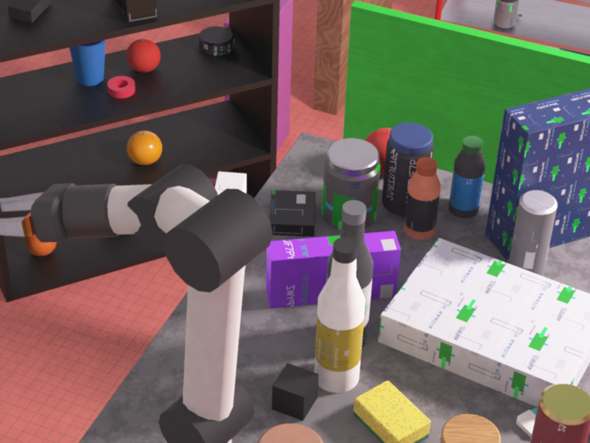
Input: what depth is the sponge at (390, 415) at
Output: 1.65 m
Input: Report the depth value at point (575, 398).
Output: 1.56 m
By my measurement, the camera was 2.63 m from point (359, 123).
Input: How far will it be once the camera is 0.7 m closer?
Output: 1.93 m
